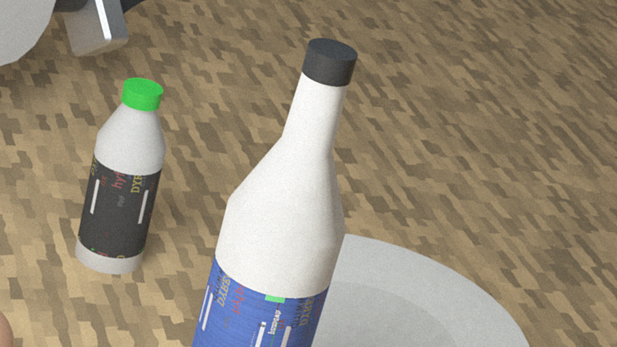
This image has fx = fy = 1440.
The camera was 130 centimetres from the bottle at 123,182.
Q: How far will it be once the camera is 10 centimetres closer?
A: 120 centimetres
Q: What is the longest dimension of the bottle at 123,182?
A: roughly 18.8 centimetres
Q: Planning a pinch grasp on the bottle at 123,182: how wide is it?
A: roughly 6.2 centimetres
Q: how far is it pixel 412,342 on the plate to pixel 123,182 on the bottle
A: roughly 31.4 centimetres
